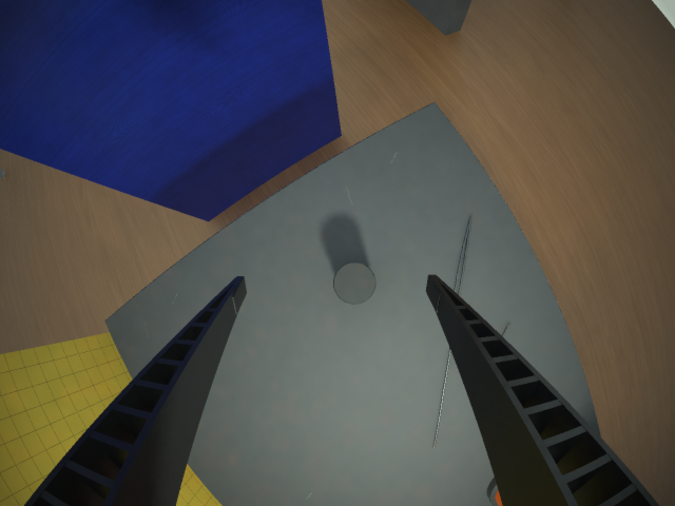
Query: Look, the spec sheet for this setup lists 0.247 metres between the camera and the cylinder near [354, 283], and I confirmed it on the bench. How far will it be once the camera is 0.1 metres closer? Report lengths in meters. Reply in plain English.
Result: Going by the figure you gave, it's 0.147 metres.
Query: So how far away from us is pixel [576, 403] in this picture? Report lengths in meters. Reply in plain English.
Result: The z-distance from the camera to pixel [576, 403] is 0.275 metres.
